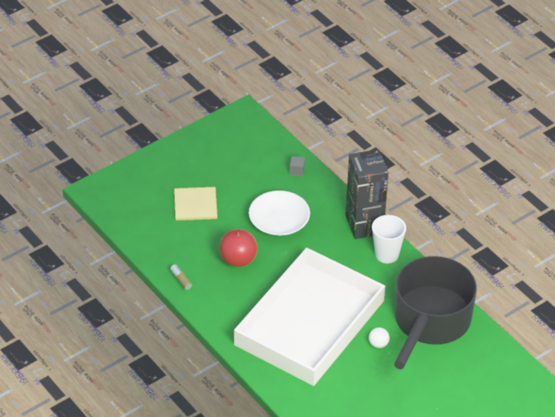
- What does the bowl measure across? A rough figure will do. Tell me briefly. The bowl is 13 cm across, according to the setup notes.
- According to the information above, 13 cm.
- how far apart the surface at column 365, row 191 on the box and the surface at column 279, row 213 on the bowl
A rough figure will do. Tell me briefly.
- Straight line: 24 cm.
